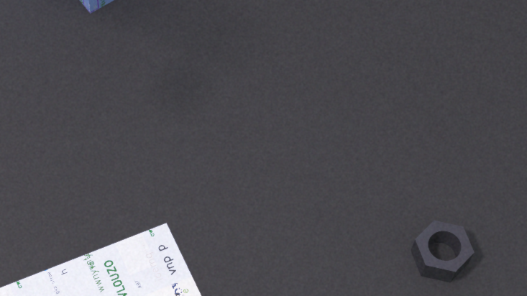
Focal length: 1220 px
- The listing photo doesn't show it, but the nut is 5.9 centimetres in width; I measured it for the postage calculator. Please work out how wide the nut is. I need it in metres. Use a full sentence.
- The width of the nut is 0.059 metres.
